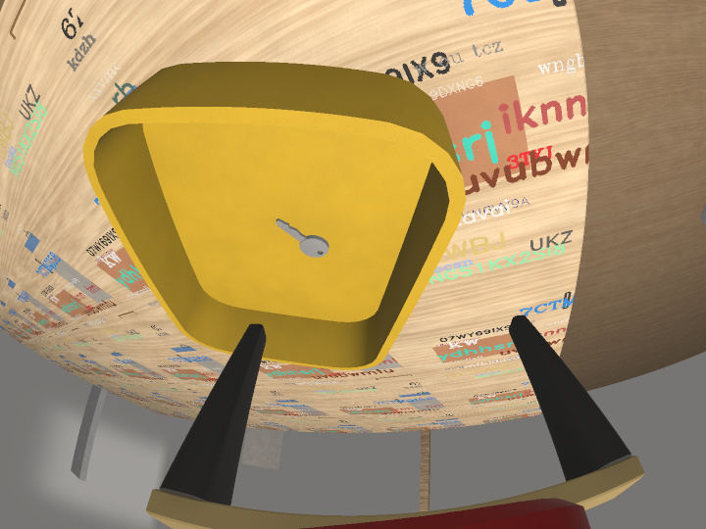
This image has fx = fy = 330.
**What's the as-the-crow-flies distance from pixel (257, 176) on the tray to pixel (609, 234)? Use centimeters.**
158 centimetres

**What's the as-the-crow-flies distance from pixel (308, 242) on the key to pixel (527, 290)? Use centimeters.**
18 centimetres

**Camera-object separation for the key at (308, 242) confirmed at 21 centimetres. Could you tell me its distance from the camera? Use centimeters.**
21 centimetres

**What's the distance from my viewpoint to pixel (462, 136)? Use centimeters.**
15 centimetres

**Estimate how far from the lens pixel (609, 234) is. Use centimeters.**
117 centimetres

